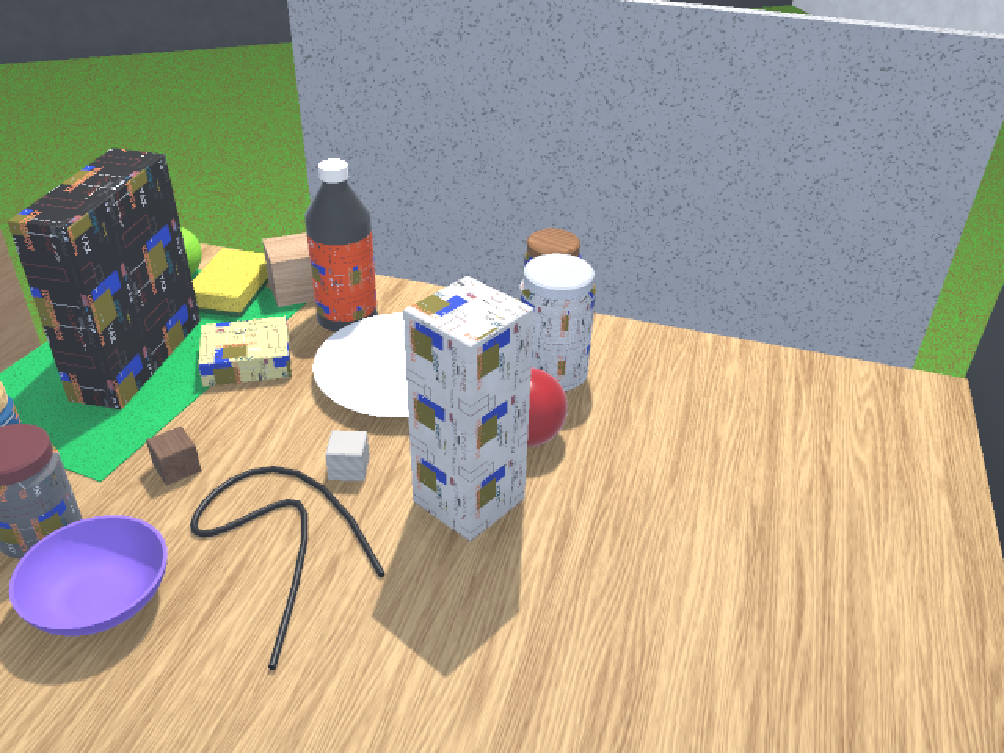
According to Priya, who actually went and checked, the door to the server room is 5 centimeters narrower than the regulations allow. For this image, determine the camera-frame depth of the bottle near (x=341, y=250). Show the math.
Real span ≈ 18.1 cm
Opposite edges: (331, 160), (350, 324)
Apparent span = √((350 - 331)² + (324 - 160)²) = 165 px
Focal length ≈ 900 px
Depth = focal length · real span / apparent span = 900 · 18.1 / 165 = 98.7 cm
